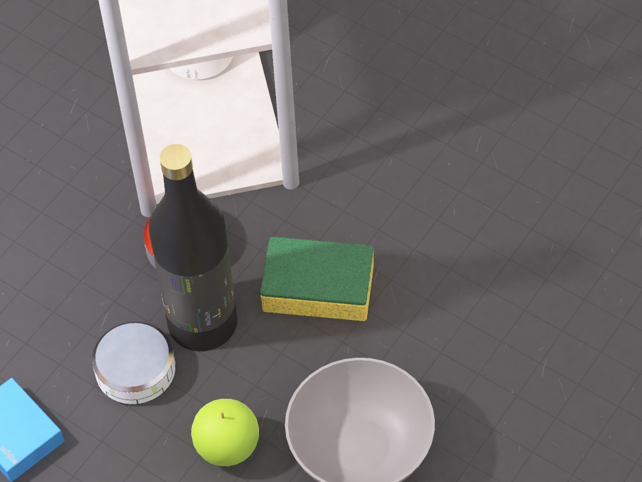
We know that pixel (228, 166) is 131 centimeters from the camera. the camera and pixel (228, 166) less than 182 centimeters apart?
Yes
